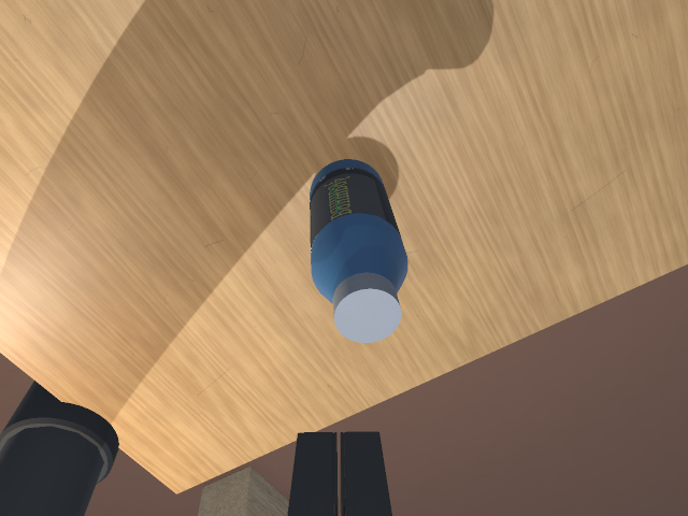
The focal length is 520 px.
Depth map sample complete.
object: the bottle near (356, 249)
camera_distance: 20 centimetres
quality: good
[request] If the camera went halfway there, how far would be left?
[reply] 10 centimetres
